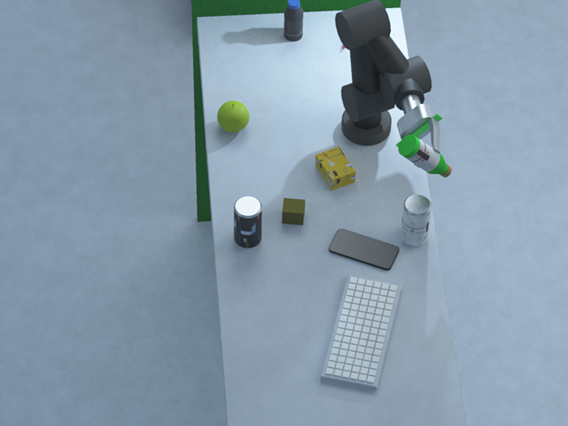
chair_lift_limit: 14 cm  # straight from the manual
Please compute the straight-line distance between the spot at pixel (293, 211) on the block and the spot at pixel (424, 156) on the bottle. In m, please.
roughly 0.35 meters
